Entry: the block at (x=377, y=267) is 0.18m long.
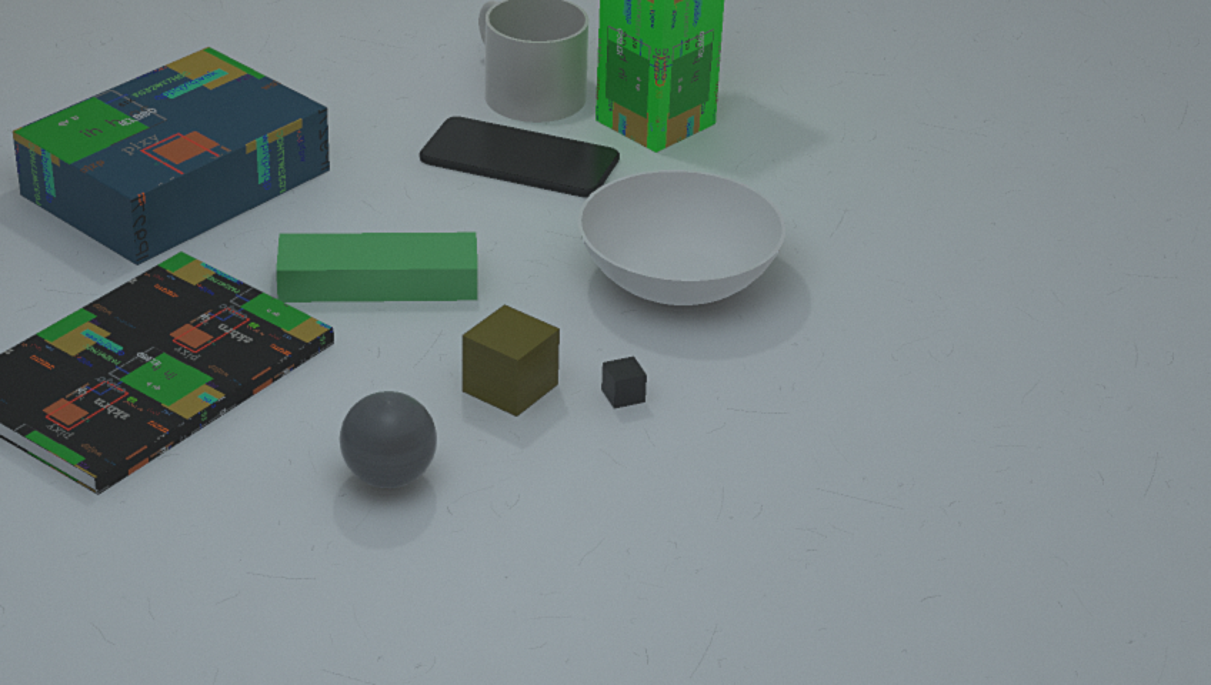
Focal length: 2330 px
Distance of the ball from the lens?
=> About 1.84m.
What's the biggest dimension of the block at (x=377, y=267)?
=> 0.18m.
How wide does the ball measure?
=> About 0.08m.
